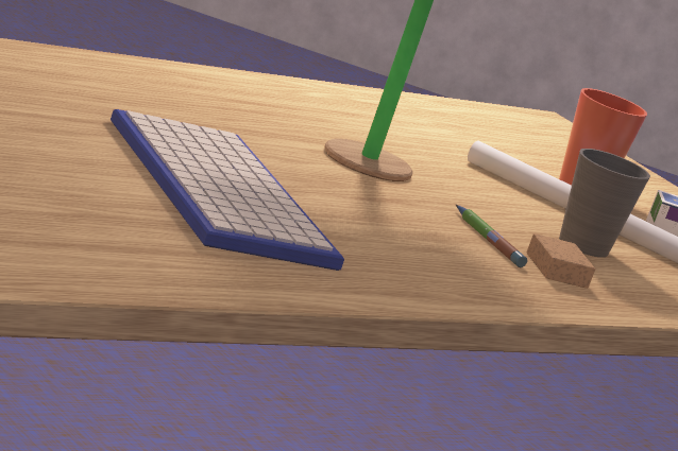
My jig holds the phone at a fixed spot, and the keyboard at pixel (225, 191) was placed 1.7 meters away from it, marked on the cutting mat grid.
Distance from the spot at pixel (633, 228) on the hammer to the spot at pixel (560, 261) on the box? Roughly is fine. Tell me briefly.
0.2 meters
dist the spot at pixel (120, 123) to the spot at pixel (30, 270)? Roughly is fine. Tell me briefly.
It comes to 0.4 meters.
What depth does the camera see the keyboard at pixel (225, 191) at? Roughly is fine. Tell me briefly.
Depth: 1.7 meters.
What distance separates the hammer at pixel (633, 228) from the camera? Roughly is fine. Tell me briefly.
2 meters.
